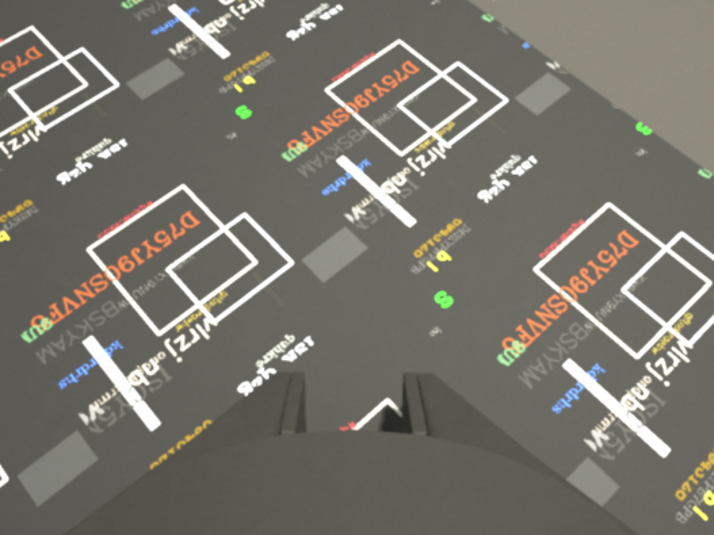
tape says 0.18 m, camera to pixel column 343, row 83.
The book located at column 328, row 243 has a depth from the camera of 0.156 m.
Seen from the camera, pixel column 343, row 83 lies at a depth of 0.18 m.
